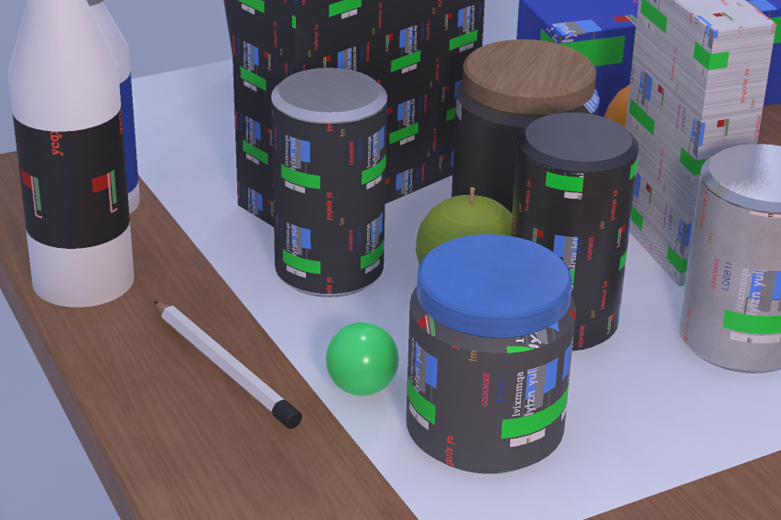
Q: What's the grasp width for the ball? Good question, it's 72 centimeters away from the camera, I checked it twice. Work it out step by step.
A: Distance from the camera ≈ 72.0 cm (from the question)
Edge pixels: (325, 358), (398, 358)
Size in pixels = 398 - 325 = 73 px
Focal length ≈ 1630 px
Actual size = distance from the camera * size in pixels / focal length = 72.0 * 73 / 1630 = 3.2 cm
